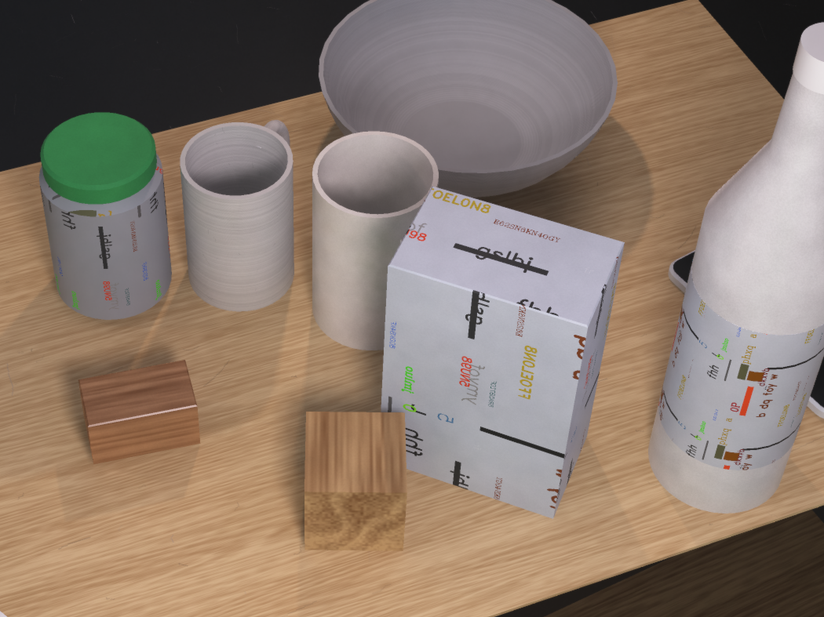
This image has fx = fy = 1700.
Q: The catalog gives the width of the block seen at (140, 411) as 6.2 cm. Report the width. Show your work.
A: Actual size = 6.2 cm (from the question)
There's nothing to calculate: the width is 6.2 cm.
